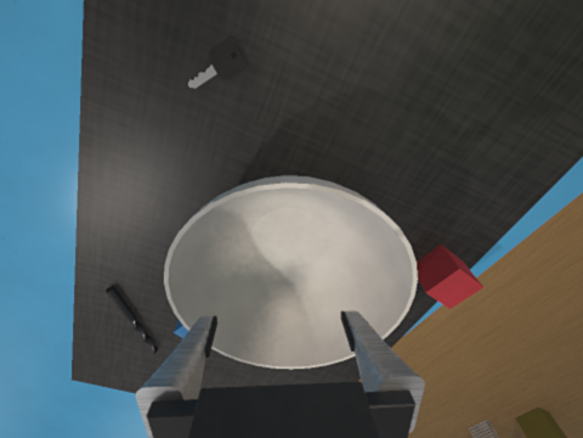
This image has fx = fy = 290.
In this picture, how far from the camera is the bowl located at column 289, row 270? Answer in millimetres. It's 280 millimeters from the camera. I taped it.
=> 280 millimeters.
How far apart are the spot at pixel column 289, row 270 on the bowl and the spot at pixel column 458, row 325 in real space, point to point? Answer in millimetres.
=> Straight line: 1439 millimeters.
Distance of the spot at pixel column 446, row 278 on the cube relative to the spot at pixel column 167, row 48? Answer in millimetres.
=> I get 272 millimeters.
